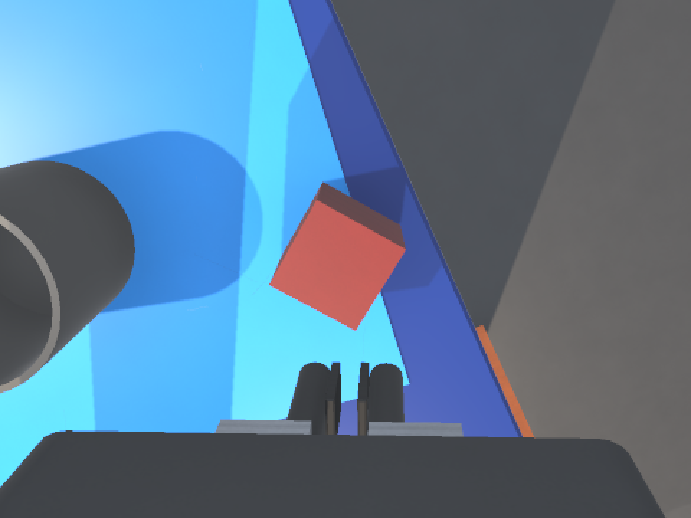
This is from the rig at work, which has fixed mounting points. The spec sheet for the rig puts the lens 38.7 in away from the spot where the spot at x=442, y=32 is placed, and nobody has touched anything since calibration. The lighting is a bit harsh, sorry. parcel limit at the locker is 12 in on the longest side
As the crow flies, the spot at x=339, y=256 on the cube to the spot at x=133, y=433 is 6.7 in.
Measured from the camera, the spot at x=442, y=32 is 38.7 in away.
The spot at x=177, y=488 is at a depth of 3.6 in.
